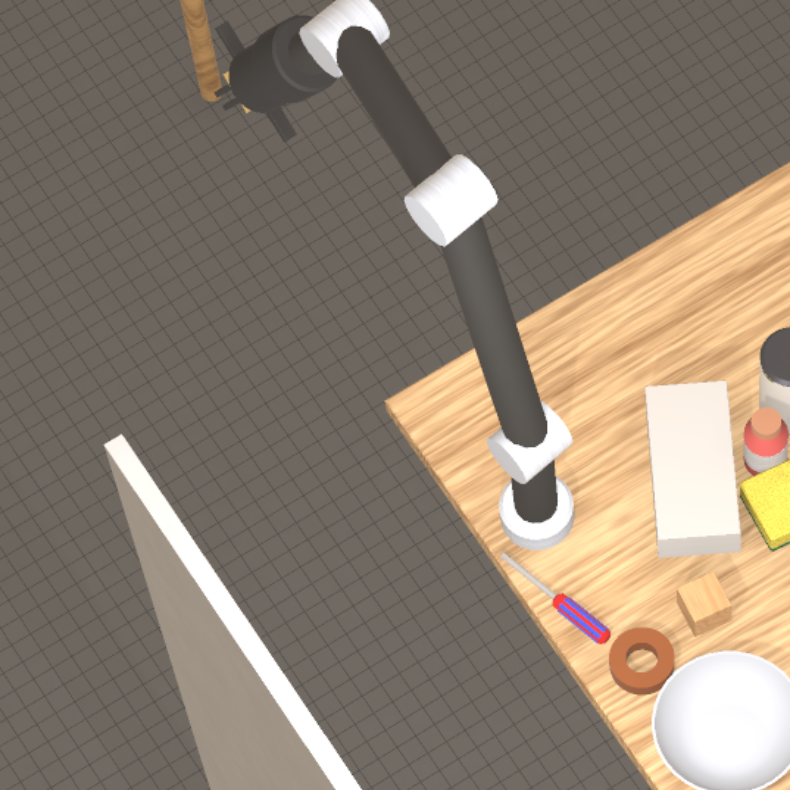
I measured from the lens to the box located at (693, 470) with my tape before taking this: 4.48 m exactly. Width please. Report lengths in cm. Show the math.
Depth = 448.0 cm (given)
Opposite edges: (652, 472), (733, 465)
Size in the image = sqrt((733 - 652)^2 + (472 - 465)^2) = 81 px
Focal length ≈ 4490 px
Physical size = depth * size in the image / focal length = 448.0 * 81 / 4490 = 8.1 cm
